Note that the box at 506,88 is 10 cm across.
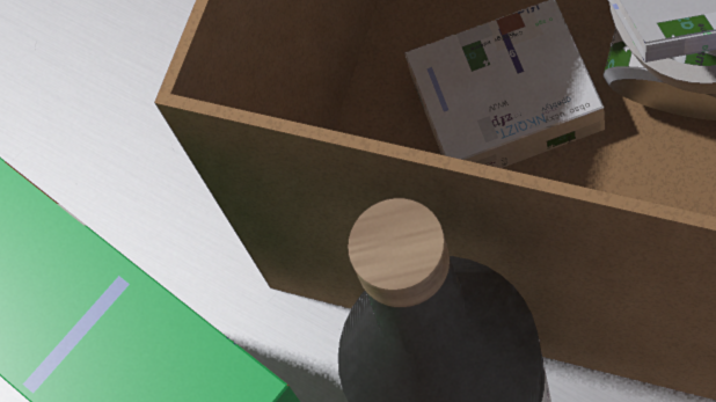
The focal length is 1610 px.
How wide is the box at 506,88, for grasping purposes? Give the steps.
Physical size ~ 10.0 cm, as given
No estimate is needed, so the answer is 10.0 cm.
